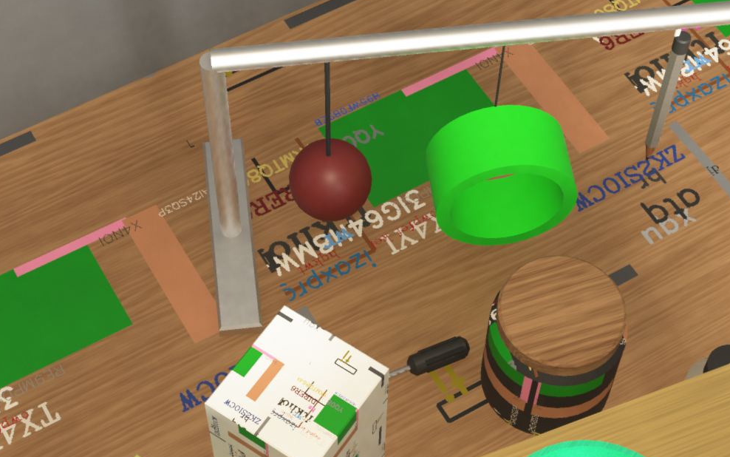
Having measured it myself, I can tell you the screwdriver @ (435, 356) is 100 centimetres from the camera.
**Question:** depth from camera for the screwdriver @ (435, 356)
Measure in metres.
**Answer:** 1 meter

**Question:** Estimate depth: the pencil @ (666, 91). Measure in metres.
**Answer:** about 0.974 meters

